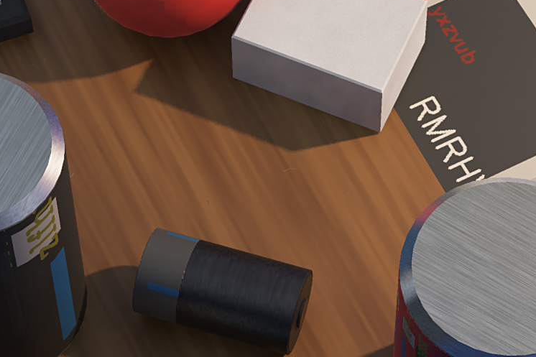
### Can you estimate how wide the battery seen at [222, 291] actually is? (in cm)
I'd put it at 3.3 cm.

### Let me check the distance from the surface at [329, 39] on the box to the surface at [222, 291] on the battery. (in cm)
Just about 11.7 cm.

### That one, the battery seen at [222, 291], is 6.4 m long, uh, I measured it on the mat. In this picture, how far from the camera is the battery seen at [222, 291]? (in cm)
The depth is 98.8 cm.

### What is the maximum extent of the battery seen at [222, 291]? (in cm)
About 6.4 cm, going by the photo. Is 6.4 m a typo?

